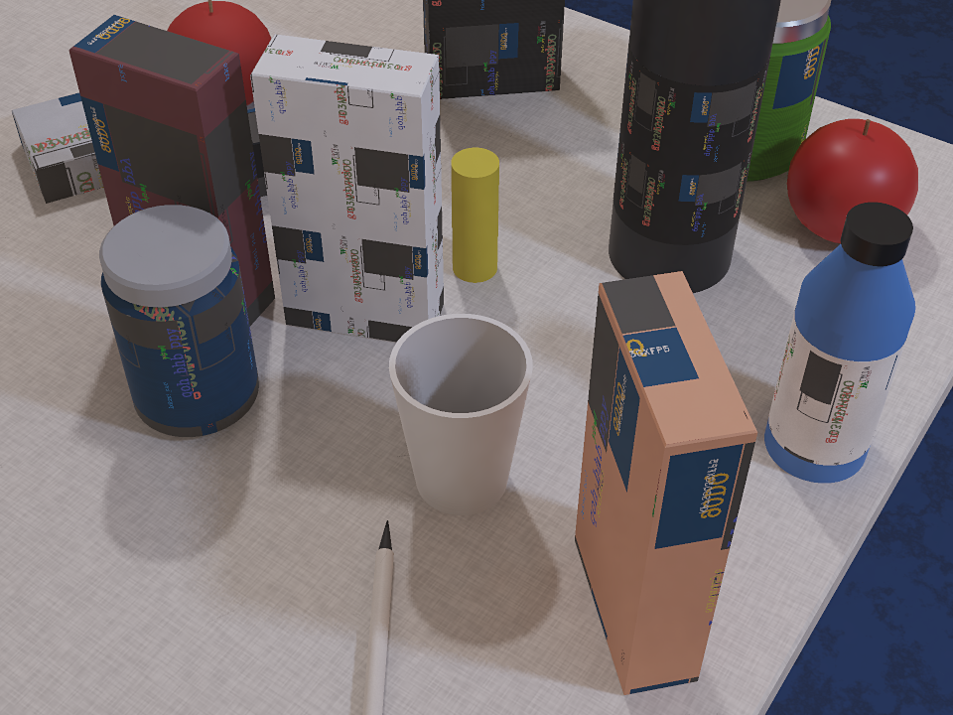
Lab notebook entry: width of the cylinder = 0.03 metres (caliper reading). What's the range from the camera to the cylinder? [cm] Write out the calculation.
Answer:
Physical size = 3.0 cm (from the question)
Edges: (452, 215), (497, 215)
Size in the image = 497 - 452 = 45 px
Focal length ≈ 1330 px
Depth = focal length * physical size / size in the image = 1330 * 3.0 / 45 = 88.7 cm
